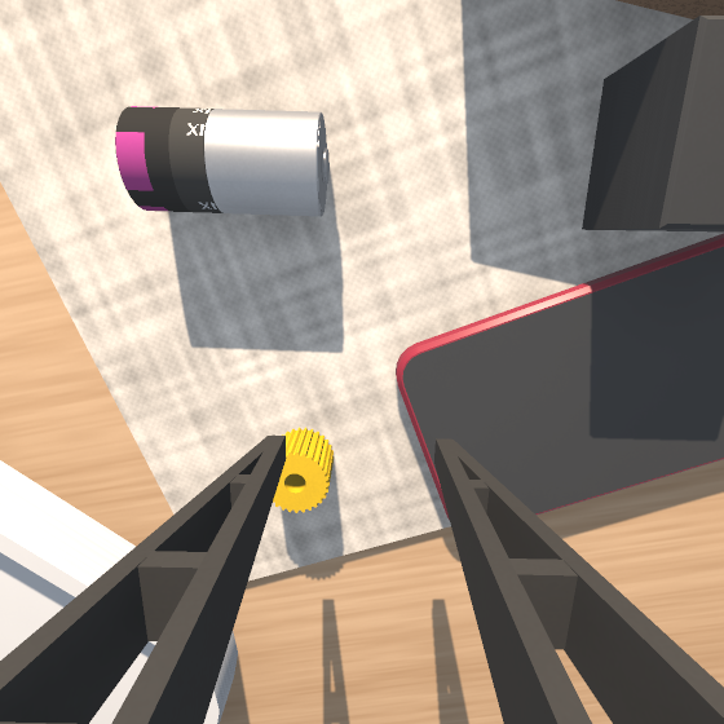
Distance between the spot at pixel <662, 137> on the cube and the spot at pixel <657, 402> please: ~0.082 m
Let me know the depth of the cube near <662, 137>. ~0.099 m
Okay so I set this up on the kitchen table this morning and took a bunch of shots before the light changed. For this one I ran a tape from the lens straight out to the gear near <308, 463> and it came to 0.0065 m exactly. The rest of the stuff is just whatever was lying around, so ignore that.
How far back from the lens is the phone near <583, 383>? ~0.142 m
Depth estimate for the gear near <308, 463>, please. It looks closer to 0.14 m, so I'd double-check that 0.0065 m.
